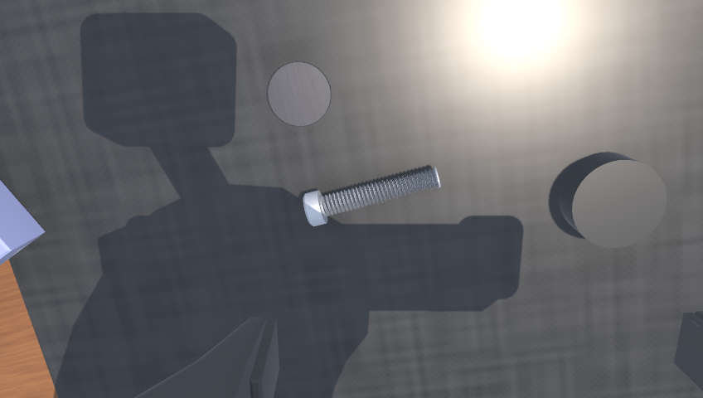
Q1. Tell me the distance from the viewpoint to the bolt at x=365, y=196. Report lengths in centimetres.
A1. around 18.5 cm

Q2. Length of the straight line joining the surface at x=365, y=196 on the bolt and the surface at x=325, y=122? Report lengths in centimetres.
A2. around 3 cm

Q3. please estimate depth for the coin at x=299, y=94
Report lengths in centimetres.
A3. around 18.3 cm

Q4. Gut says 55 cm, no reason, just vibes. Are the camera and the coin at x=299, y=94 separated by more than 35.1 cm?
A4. no

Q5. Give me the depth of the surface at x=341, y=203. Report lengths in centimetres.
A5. around 18.6 cm

